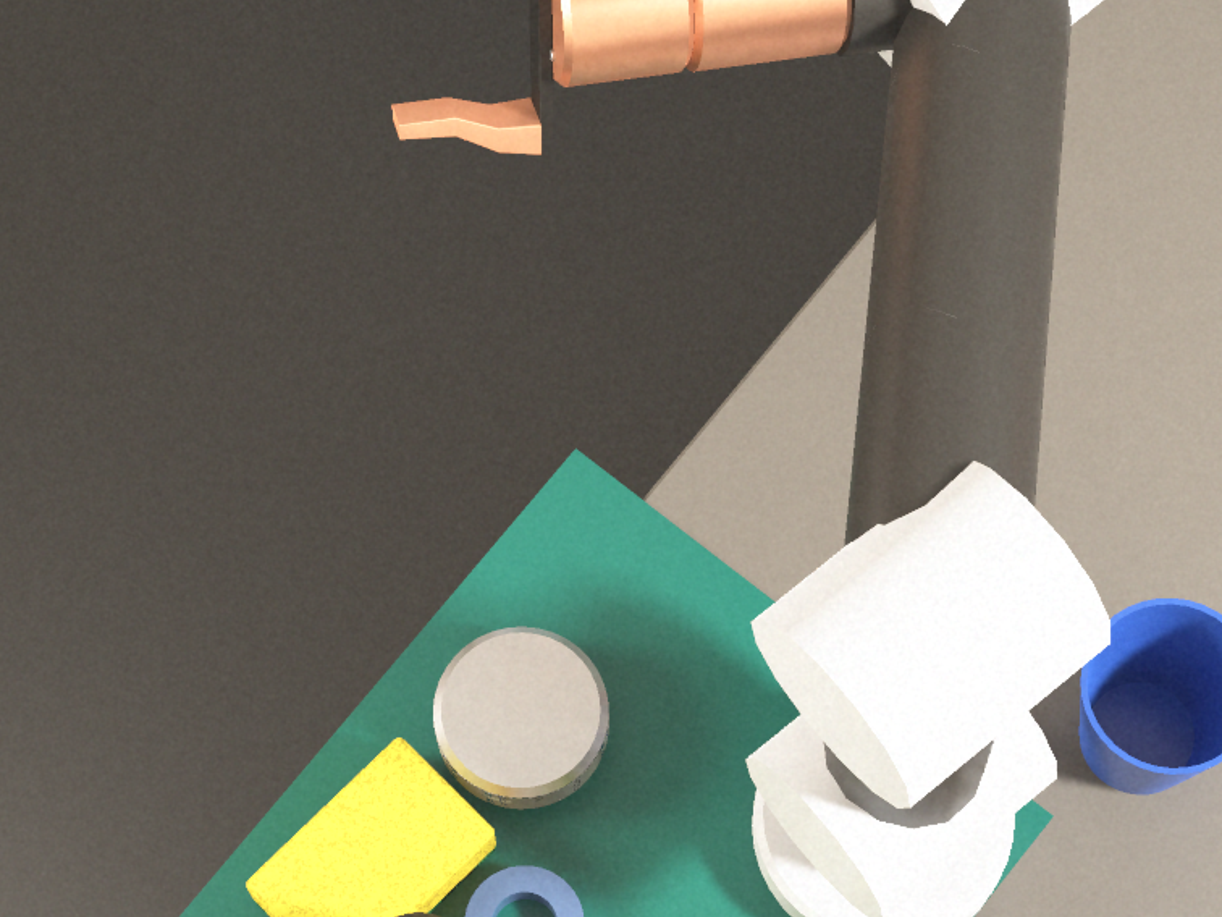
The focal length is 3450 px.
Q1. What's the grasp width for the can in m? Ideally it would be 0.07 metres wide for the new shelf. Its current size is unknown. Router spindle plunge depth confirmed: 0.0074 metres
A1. 0.08 metres

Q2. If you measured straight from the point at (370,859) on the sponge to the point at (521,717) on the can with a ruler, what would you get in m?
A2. They're about 0.1 metres apart.

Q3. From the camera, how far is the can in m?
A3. Approximately 1.66 metres.

